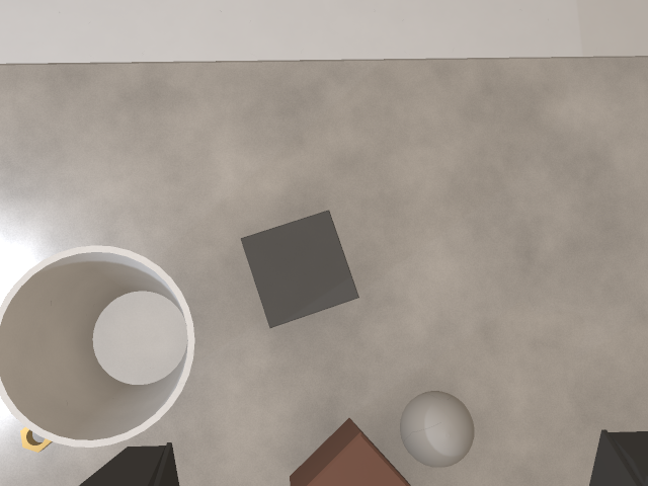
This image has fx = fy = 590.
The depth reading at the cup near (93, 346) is 35.1 cm.
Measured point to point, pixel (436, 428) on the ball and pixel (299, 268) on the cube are 11.6 cm apart.
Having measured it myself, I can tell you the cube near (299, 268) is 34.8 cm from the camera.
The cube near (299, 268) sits 34.8 cm from the camera.
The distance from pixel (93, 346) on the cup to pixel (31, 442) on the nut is 6.8 cm.
